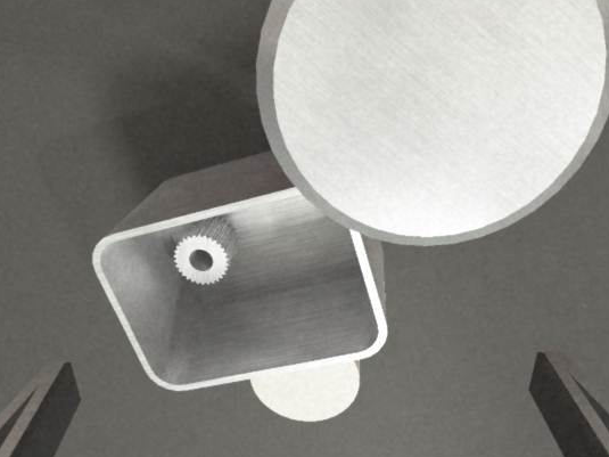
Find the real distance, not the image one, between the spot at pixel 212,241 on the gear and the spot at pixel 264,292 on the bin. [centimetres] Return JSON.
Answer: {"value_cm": 4.6}
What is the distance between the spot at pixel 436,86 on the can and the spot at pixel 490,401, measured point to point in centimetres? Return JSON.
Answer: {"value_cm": 22.1}
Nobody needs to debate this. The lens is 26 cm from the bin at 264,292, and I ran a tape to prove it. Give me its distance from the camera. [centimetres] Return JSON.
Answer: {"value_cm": 26}
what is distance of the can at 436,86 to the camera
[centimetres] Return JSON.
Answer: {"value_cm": 9.7}
